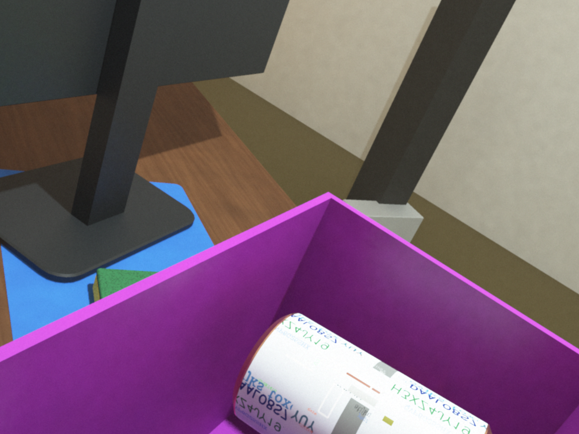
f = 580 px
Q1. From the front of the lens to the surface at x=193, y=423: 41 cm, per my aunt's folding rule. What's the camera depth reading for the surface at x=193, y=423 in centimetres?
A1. 41 cm

